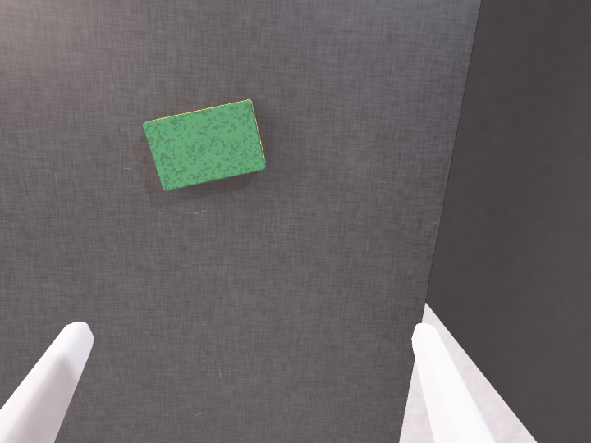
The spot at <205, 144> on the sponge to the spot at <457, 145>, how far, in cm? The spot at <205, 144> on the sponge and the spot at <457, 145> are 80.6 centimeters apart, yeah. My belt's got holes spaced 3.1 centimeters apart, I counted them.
80.6
